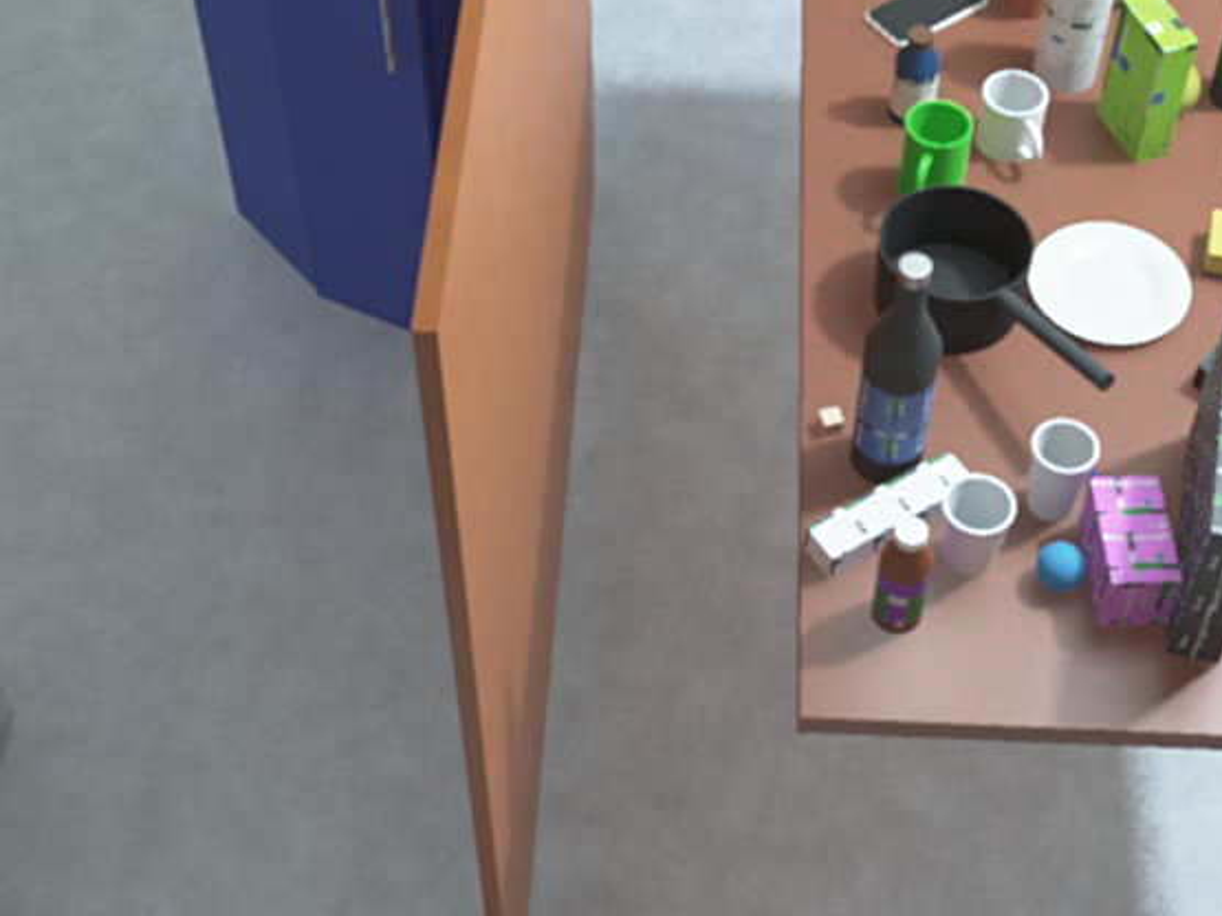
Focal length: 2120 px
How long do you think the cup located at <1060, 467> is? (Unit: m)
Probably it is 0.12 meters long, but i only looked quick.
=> 0.1
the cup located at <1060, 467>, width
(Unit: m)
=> 0.06
